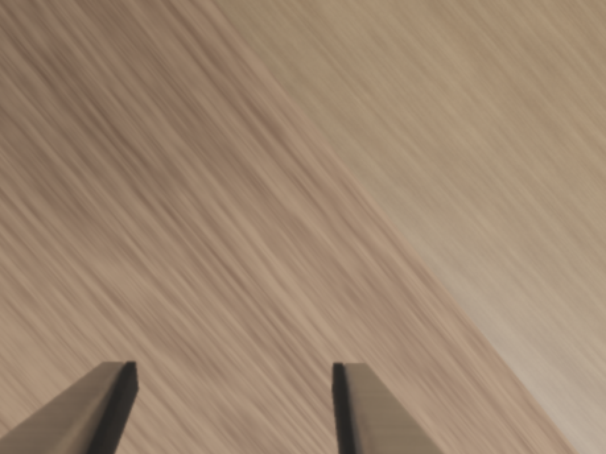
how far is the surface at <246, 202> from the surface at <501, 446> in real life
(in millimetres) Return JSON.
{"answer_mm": 124}

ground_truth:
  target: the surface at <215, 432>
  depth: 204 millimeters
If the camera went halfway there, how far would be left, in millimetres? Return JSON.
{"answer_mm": 102}

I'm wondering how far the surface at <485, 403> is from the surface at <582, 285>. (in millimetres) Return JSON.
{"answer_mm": 53}

